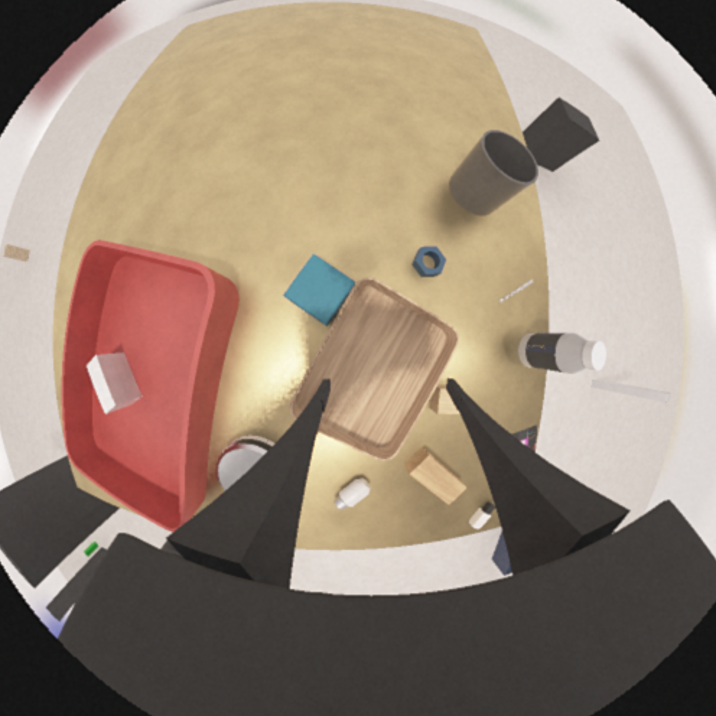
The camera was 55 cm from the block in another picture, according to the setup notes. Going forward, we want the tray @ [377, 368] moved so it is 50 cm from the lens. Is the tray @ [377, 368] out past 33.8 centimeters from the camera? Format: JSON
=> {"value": false}
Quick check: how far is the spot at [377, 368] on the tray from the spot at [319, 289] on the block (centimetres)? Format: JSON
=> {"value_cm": 10.8}
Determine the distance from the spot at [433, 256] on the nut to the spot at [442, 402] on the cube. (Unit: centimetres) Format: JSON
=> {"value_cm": 16.3}
